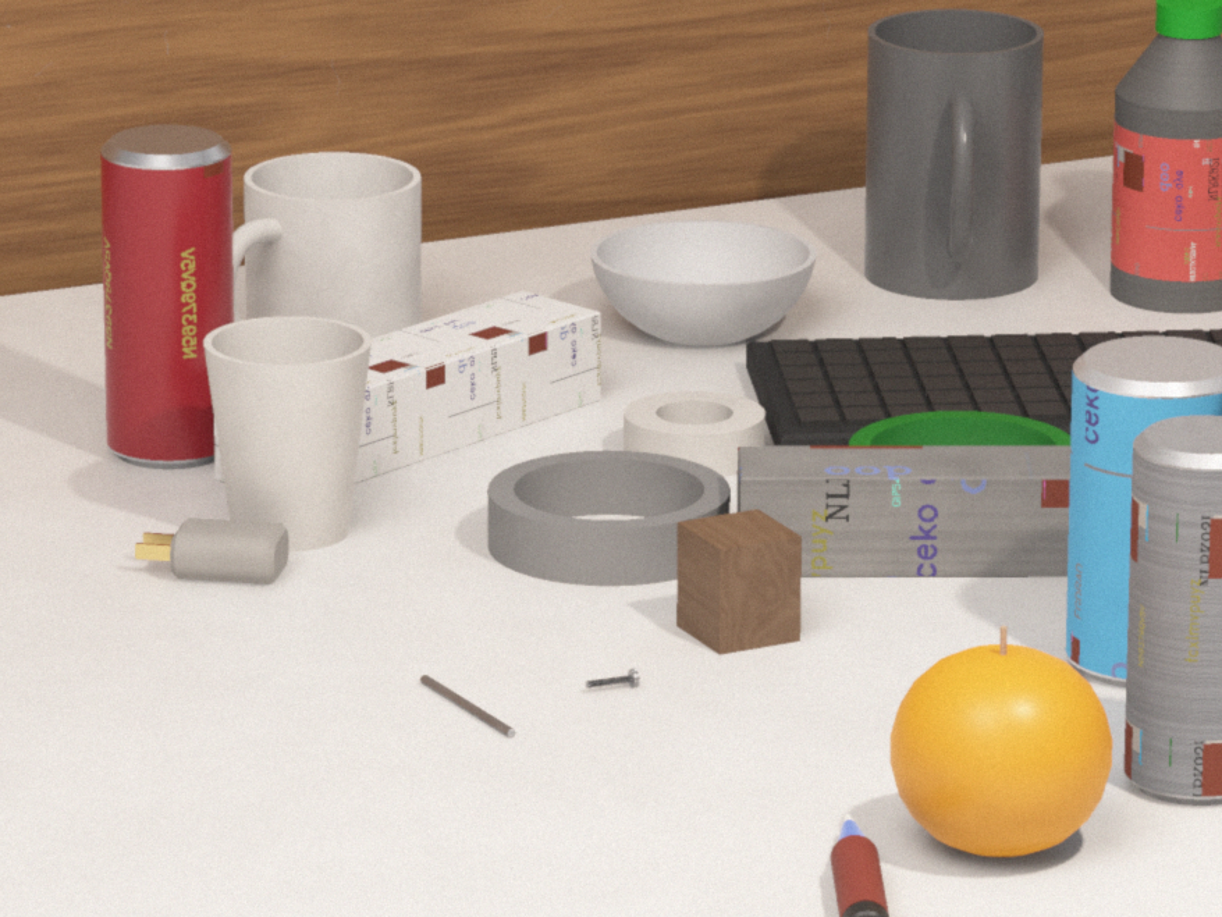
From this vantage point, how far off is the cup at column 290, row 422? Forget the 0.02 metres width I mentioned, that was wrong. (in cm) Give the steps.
True size ≈ 5.7 cm
Edge pixels: (216, 423), (358, 440)
Size in pixels = √((358 − 216)² + (440 − 423)²) = 143 px
Focal length ≈ 7130 px
Depth = focal length × true size / size in pixels = 7130 × 5.7 / 143 = 284.2 cm
